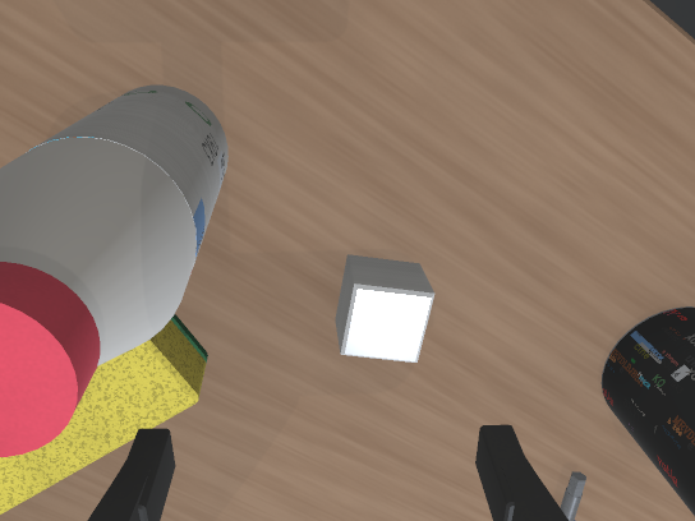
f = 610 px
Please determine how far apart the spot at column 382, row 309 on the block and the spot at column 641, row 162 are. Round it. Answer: Around 12 cm, point to point.
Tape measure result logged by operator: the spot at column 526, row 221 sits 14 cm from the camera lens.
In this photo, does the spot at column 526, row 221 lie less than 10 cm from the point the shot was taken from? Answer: No.
